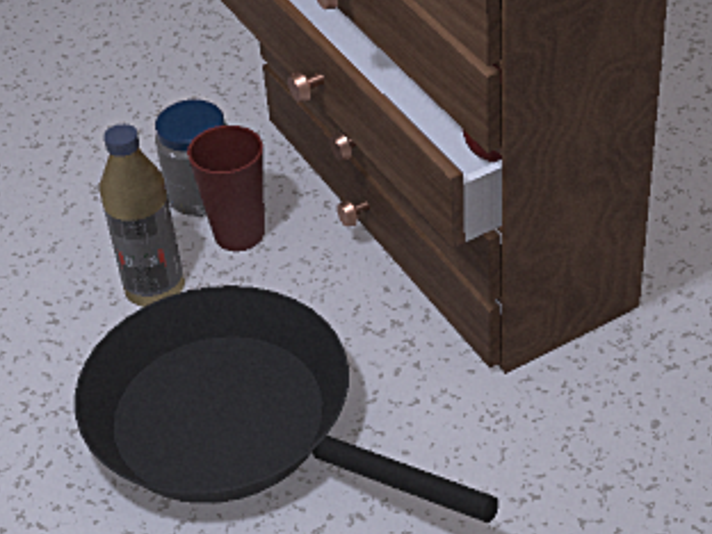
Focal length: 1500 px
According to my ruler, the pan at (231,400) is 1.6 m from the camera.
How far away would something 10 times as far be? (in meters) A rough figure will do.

16 m

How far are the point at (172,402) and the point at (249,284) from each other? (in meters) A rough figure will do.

0.2 m

